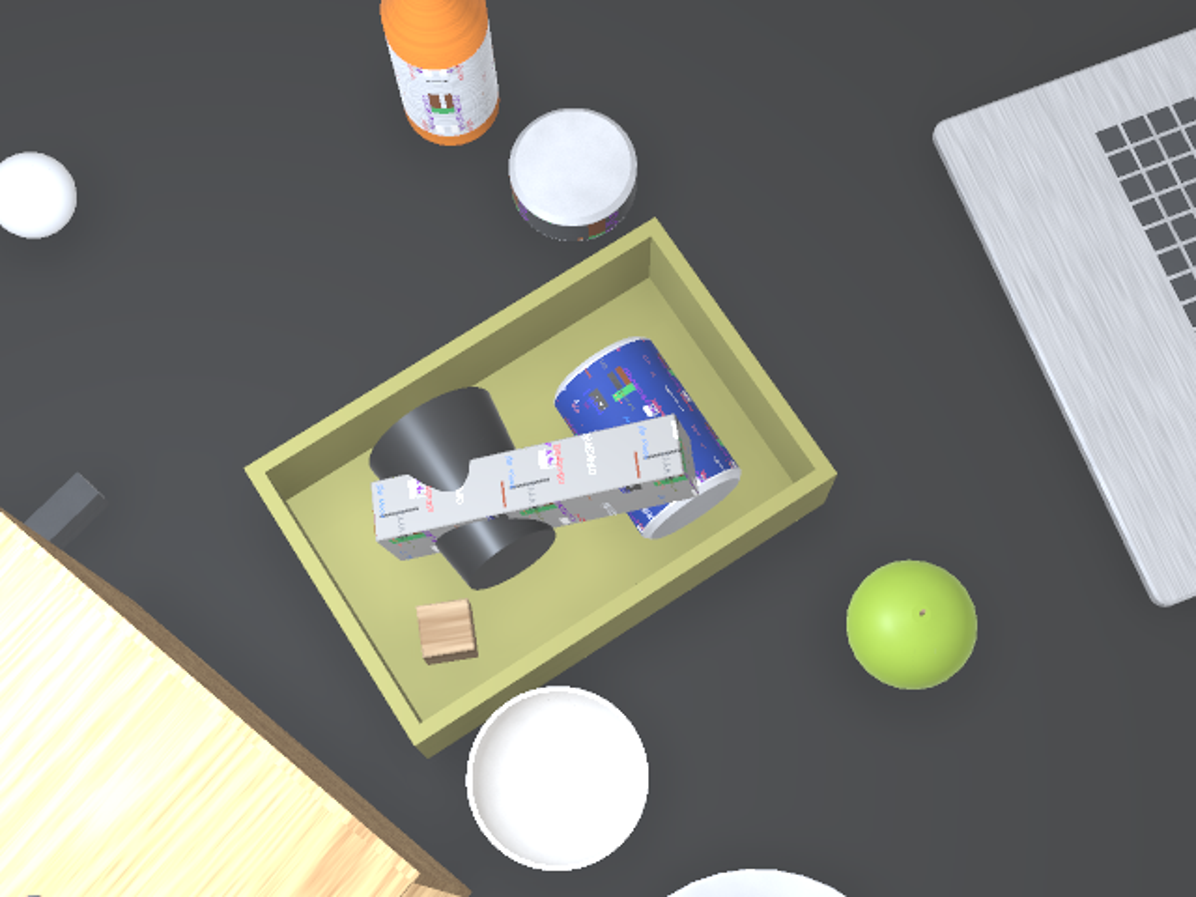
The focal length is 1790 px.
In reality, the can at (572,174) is 3.3 inches wide.
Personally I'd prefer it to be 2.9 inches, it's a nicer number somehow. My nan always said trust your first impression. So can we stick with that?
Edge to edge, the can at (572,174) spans 3.3 inches.
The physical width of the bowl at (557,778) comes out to 4.3 inches.
